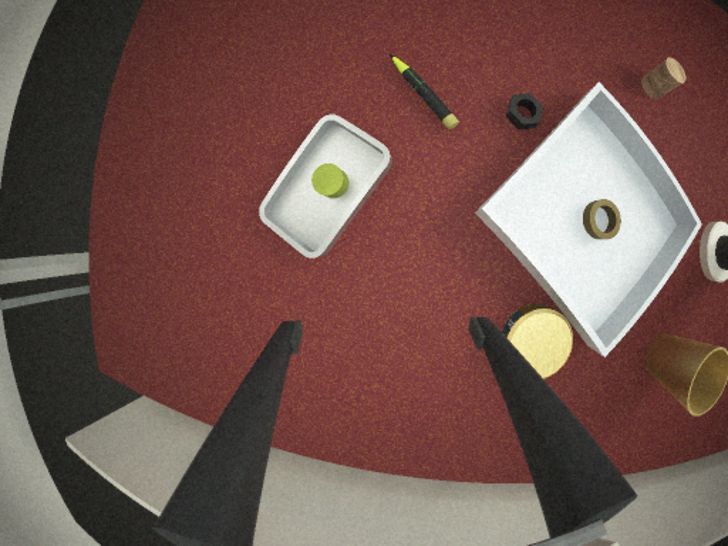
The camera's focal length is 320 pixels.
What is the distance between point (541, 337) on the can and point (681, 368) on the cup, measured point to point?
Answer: Approx. 7.7 inches
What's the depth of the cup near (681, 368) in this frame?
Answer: Approx. 8.6 inches
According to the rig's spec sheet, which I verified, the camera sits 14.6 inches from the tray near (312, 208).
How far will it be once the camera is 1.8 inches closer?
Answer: 12.8 inches
